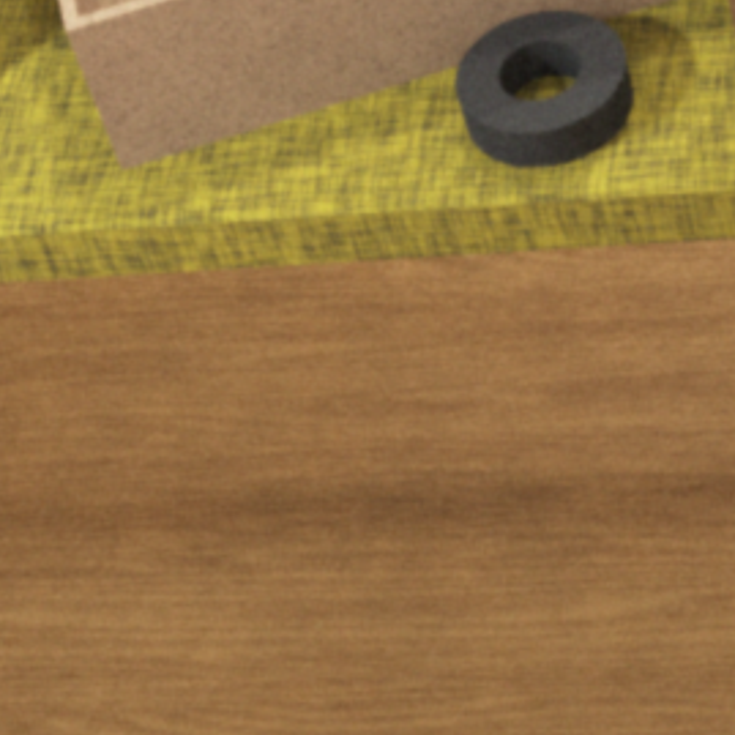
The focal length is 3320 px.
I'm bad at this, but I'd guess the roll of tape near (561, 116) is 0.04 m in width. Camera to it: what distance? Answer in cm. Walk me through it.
True size ~ 6.3 cm
Edge pixels: (463, 109), (627, 68)
Apparent size = sqrt((627 - 463)**2 + (109 - 68)**2) = 169 px
Depth = focal length * true size / apparent size = 3320 * 6.3 / 169 = 123.8 cm
